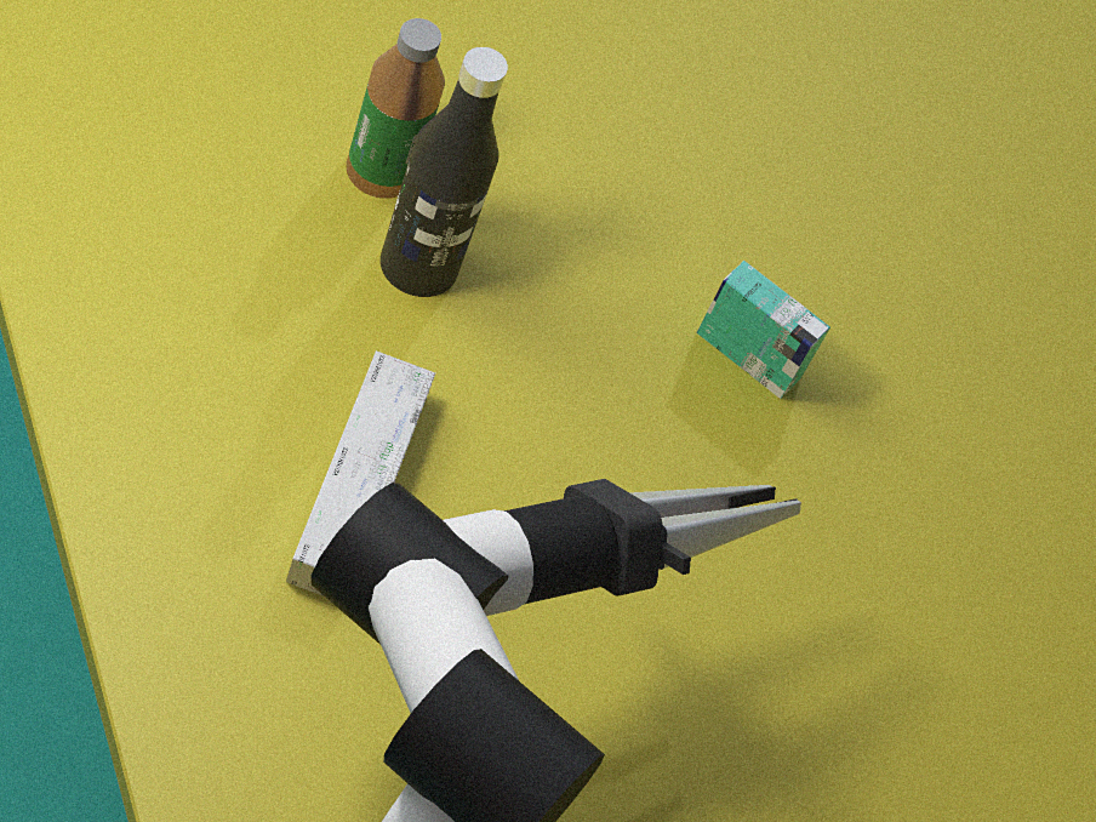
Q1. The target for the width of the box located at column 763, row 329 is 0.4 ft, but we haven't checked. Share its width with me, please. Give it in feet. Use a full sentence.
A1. For the box located at column 763, row 329, the width is 0.3 ft.

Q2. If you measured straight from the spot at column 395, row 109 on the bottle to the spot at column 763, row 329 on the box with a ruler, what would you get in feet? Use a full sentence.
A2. Measured point to point, the spot at column 395, row 109 on the bottle and the spot at column 763, row 329 on the box are 1 ft apart.

